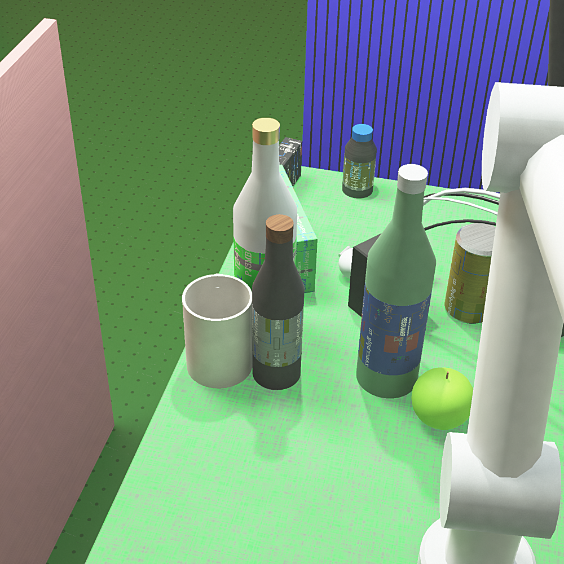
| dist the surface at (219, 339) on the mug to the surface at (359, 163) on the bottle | 443mm |
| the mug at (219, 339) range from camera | 1104mm |
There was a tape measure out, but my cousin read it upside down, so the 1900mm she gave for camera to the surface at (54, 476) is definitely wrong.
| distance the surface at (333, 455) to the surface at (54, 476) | 884mm |
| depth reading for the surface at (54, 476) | 1800mm |
